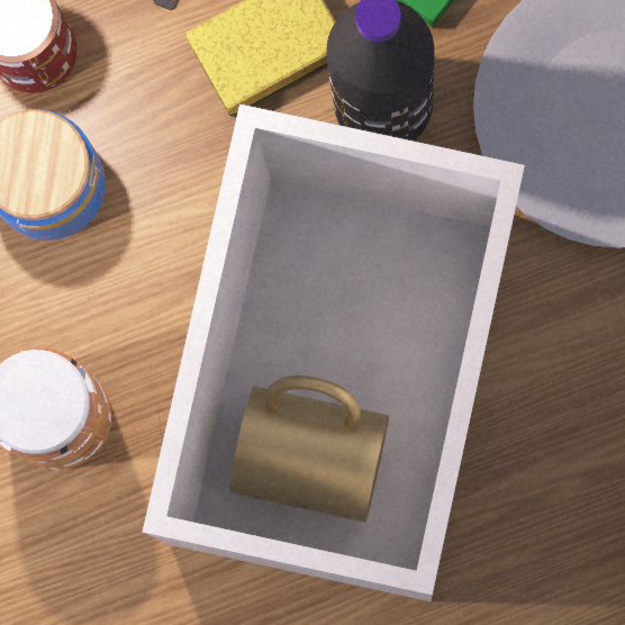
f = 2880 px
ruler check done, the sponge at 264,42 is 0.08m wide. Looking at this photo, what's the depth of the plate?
2.41m.

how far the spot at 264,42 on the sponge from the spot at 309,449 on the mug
0.35m.

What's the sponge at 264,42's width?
0.08m.

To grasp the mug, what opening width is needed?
0.11m.

